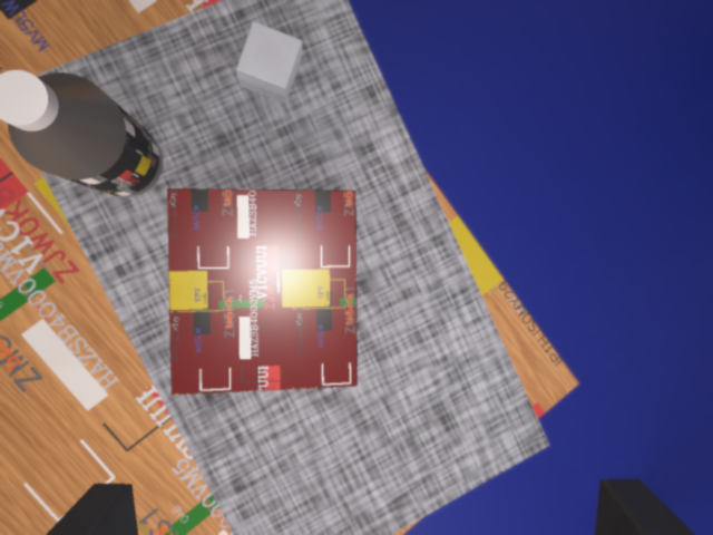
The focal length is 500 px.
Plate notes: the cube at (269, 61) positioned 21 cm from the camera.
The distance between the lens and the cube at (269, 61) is 21 cm.
